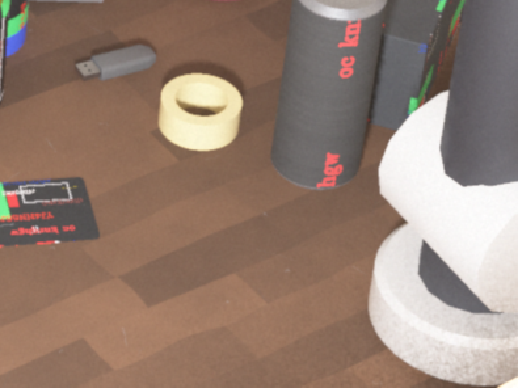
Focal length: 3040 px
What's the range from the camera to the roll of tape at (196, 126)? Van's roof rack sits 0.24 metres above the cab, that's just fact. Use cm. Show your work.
Physical span ≈ 4.8 cm
Edge pixels: (159, 112), (240, 112)
Span in the image = 240 - 159 = 81 px
Depth = focal length · physical span / span in the image = 3040 · 4.8 / 81 = 180.1 cm
